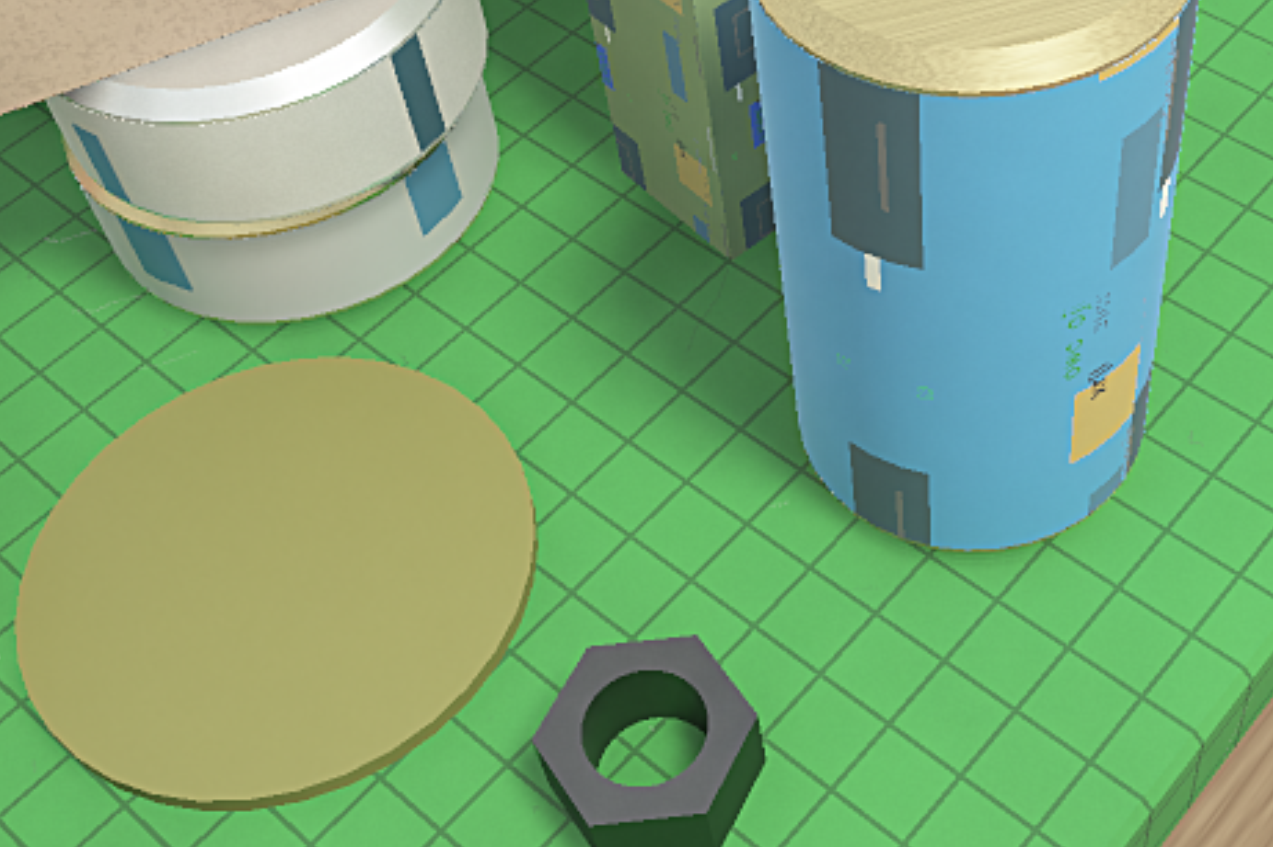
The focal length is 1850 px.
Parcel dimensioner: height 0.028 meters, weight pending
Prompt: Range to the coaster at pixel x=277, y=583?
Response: 0.338 meters

